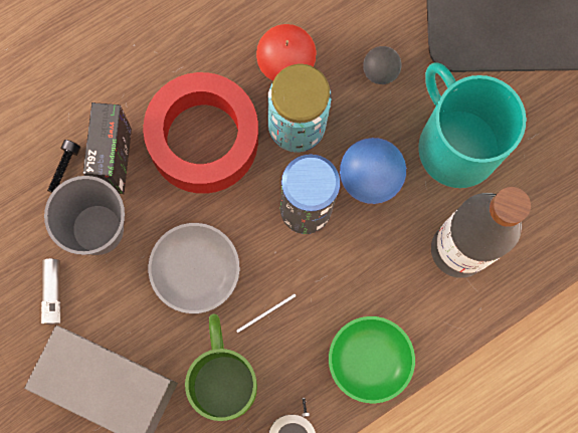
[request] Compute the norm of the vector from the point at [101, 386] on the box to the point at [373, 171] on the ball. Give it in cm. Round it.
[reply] Roughly 33 centimetres
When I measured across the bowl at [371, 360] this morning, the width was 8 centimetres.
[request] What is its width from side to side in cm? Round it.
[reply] 8 centimetres
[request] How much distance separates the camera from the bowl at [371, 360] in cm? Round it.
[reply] Roughly 99 centimetres
